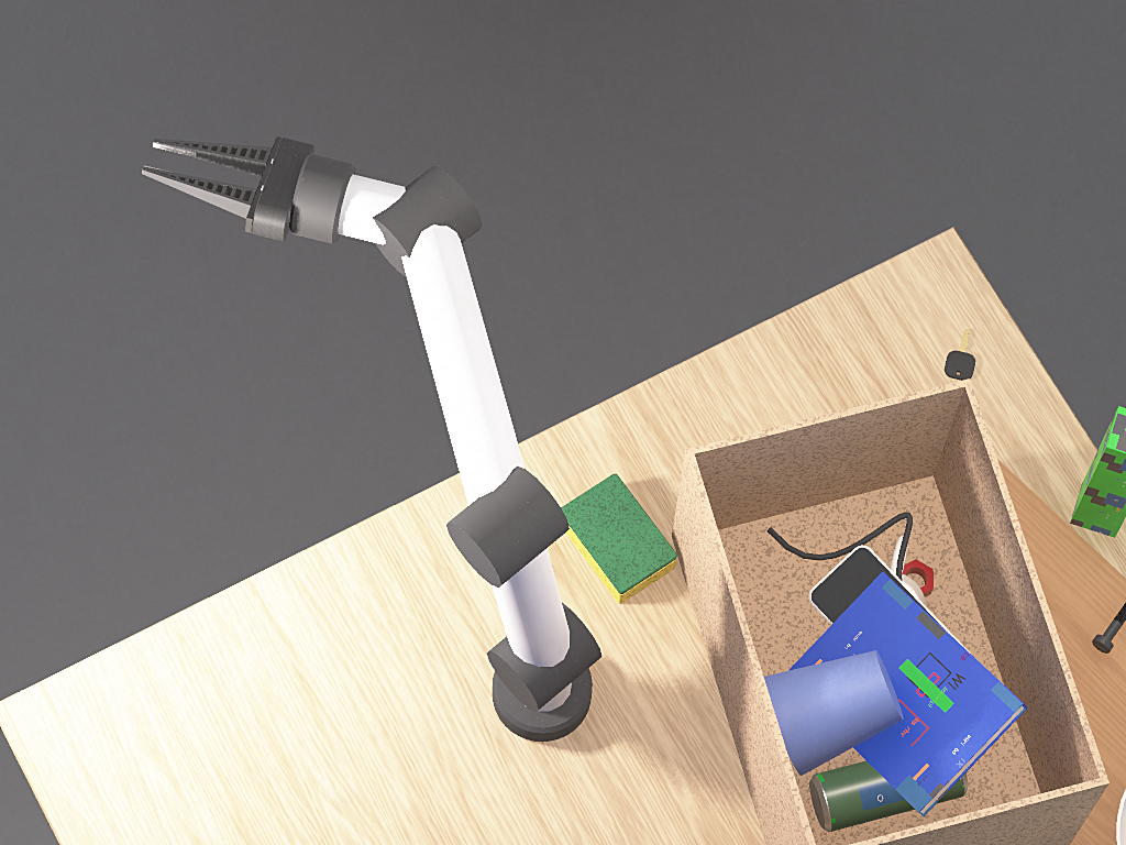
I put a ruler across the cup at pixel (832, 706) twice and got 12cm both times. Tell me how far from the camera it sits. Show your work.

Actual size ≈ 12.0 cm (as stated)
Edge pixels: (780, 726), (894, 690)
Apparent size = √((894 − 780)² + (726 − 690)²) = 120 px
Focal length ≈ 3350 px
Depth = focal length × actual size ÷ apparent size = 3350 × 12.0 ÷ 120 = 335.0 cm
